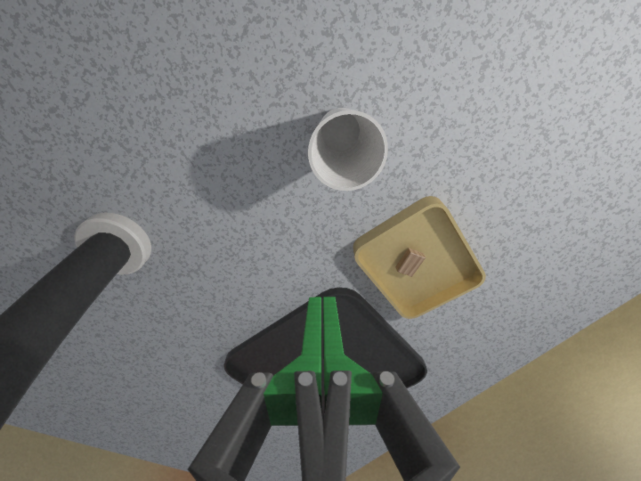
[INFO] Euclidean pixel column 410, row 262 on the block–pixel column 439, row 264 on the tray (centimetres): 5
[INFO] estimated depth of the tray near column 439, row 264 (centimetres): 45
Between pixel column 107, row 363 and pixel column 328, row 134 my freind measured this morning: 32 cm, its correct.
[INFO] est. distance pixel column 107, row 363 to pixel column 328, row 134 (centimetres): 32
